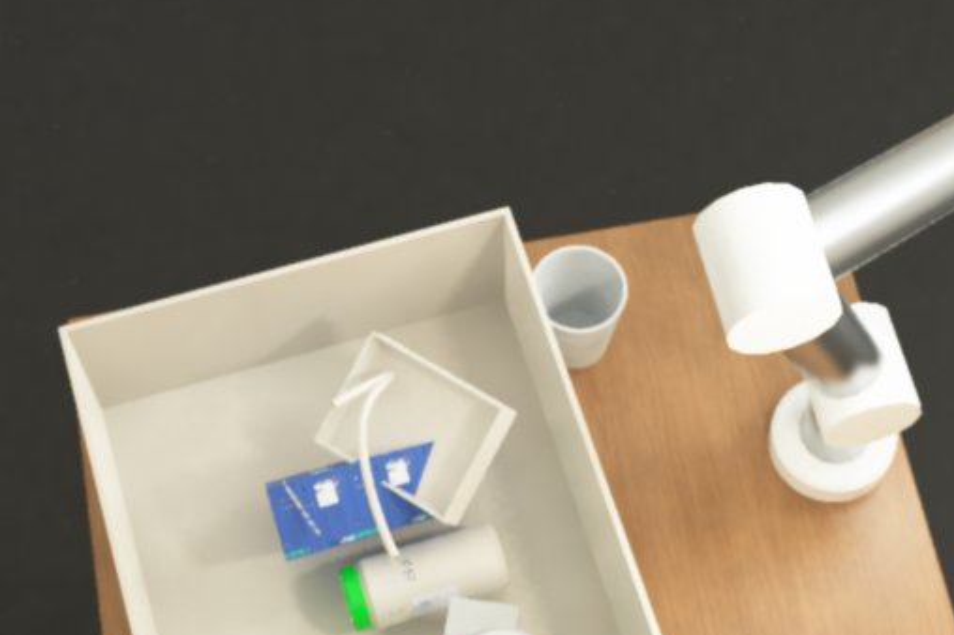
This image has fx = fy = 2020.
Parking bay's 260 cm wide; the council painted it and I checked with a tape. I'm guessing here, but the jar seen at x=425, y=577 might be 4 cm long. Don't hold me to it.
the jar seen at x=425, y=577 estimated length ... 14 cm
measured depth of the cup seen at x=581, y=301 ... 192 cm
